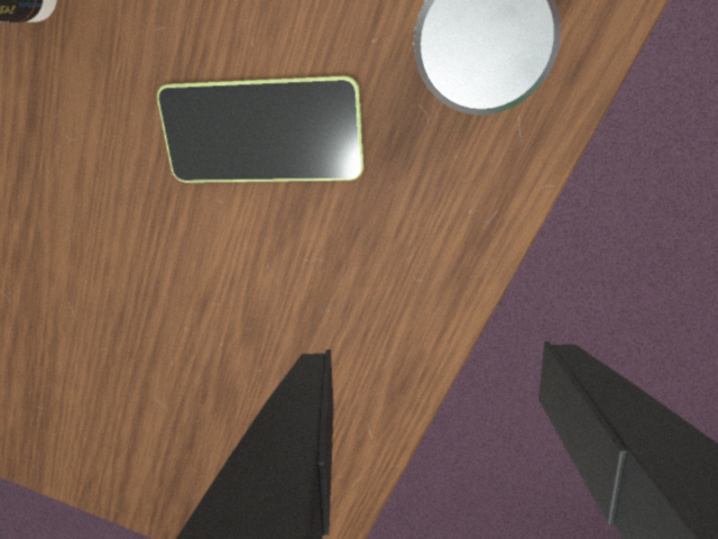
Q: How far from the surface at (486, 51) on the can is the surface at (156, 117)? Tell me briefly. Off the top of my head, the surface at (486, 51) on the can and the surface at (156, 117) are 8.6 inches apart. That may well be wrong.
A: ~10.9 inches
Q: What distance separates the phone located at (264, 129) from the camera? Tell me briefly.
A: Estimated at 16.6 inches.
